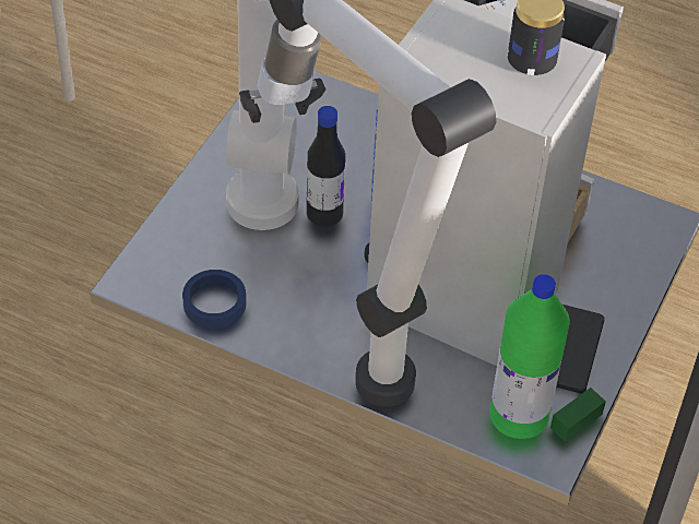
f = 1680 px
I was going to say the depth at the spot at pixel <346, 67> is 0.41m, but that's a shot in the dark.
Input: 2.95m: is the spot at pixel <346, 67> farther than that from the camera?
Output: yes
